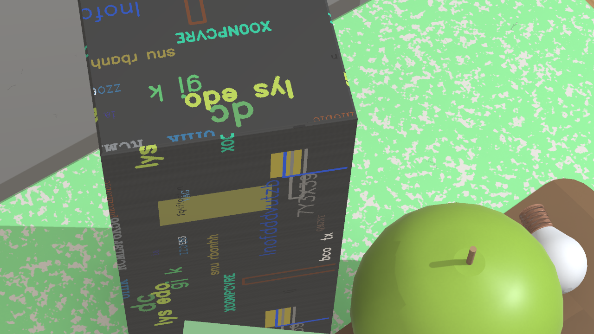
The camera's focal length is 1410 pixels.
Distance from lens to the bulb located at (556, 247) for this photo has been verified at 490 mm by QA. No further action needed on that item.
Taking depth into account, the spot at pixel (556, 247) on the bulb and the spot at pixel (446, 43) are 110 mm apart.
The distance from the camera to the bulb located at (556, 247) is 490 mm.
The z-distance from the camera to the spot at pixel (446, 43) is 562 mm.
